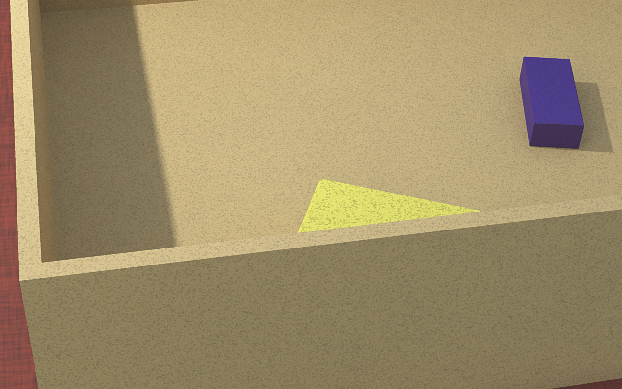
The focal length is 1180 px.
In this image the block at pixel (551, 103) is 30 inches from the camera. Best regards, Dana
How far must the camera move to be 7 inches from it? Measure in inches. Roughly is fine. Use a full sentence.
That comes to 23 inches.
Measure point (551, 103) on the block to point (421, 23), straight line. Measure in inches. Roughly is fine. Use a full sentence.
The direct distance between point (551, 103) on the block and point (421, 23) works out to 6 inches.
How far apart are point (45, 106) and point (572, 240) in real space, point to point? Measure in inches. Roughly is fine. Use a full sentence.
As the crow flies, point (45, 106) to point (572, 240) is 14 inches.
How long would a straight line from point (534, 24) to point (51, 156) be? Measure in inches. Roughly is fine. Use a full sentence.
The Euclidean distance from point (534, 24) to point (51, 156) measures 14 inches.
